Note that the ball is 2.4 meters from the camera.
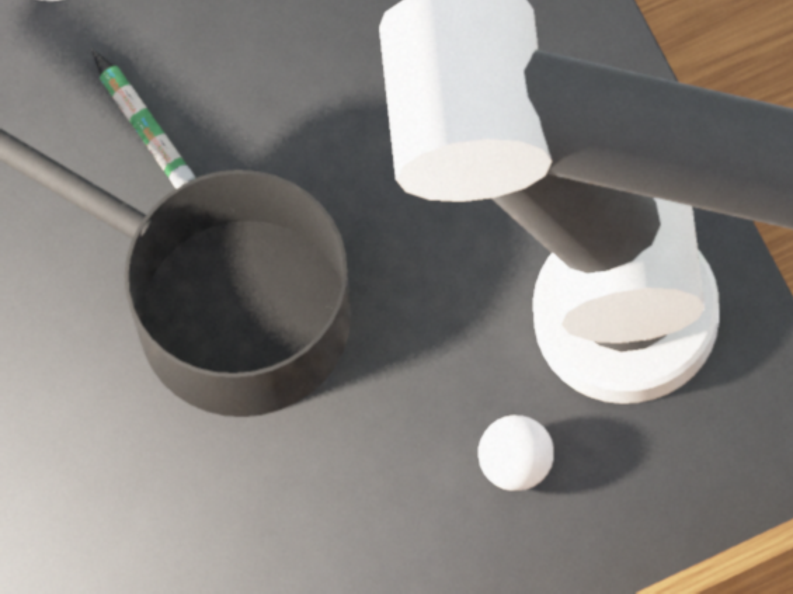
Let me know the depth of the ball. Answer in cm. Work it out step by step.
Distance from the camera = 240.0 cm, as given
There's nothing to calculate: the depth is 240.0 cm.
